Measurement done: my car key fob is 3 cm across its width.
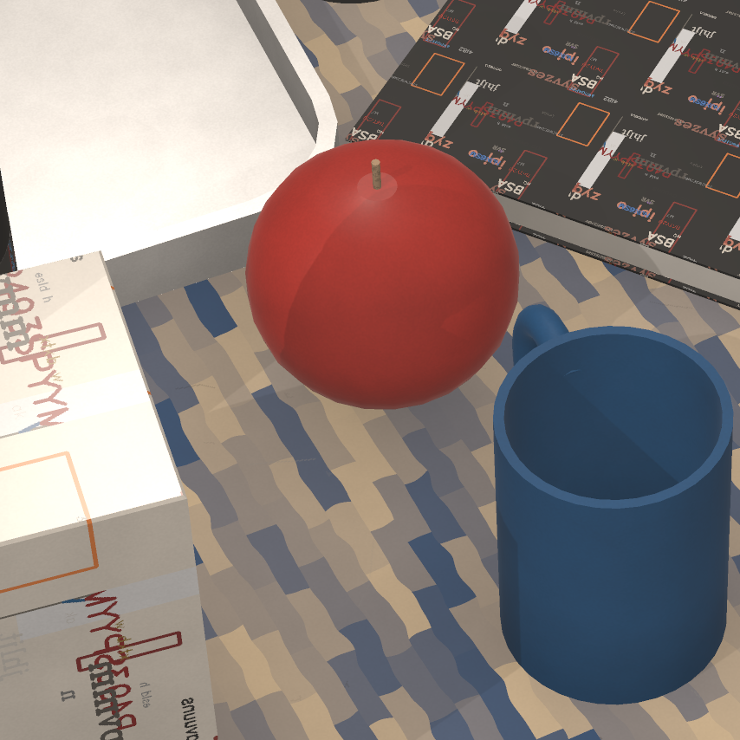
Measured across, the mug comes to 6 cm.
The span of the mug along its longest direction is 11 cm.
